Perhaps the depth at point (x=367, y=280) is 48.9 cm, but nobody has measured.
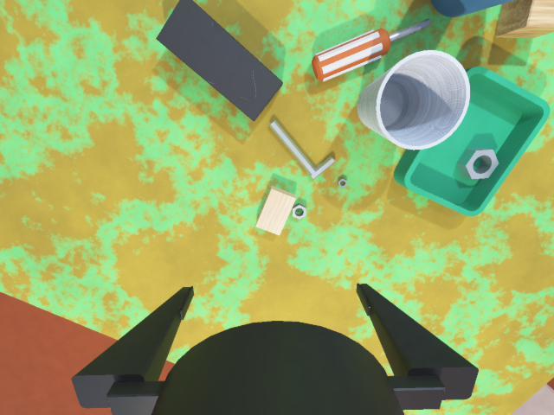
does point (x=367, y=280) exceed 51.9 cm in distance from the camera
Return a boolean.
False
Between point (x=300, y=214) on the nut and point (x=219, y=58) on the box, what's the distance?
Somewhere around 18.9 cm.
